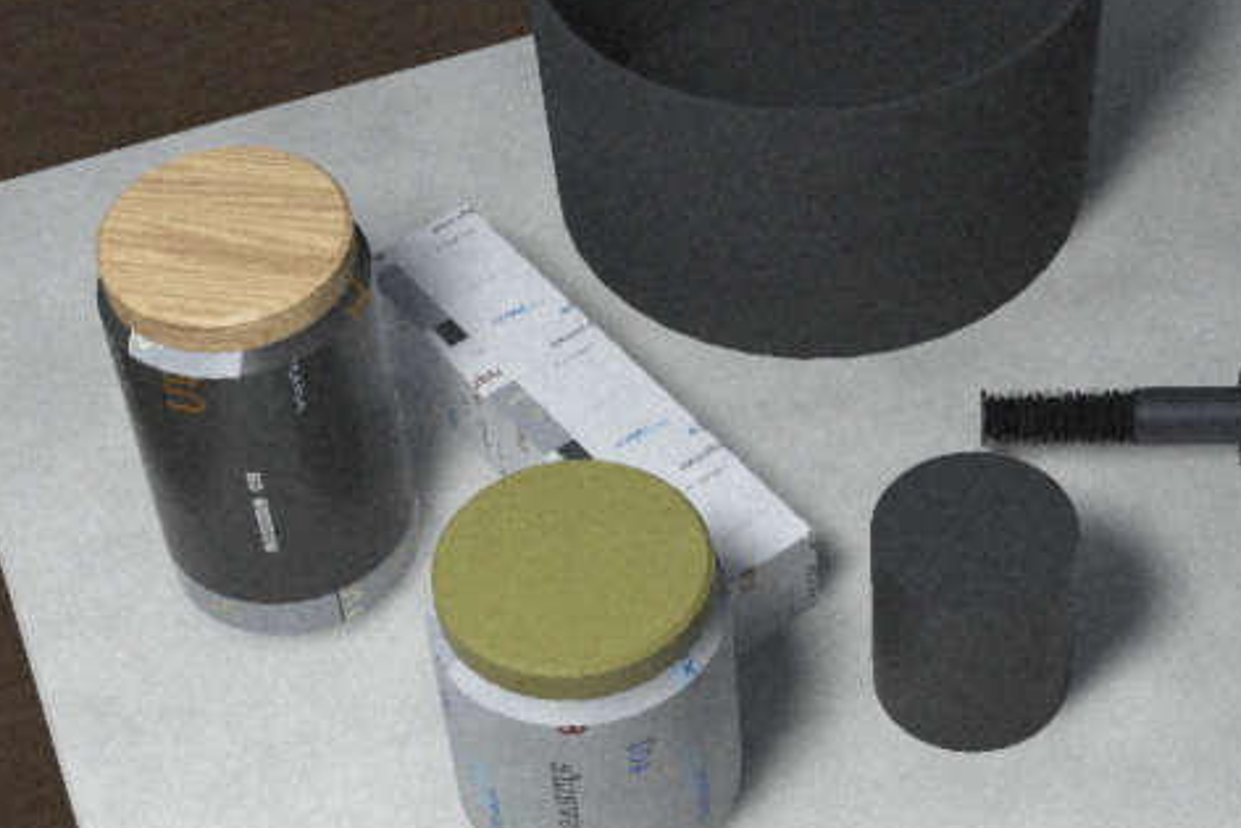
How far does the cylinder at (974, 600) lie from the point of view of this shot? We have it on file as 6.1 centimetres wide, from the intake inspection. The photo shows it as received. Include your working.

Actual size: about 6.1 cm (your figure)
Edges: (871, 601), (1074, 601)
Size in pixels = 1074 - 871 = 203 px
Focal length: about 3100 px
Depth = focal length * actual size / size in pixels = 3100 * 6.1 / 203 = 93.2 cm
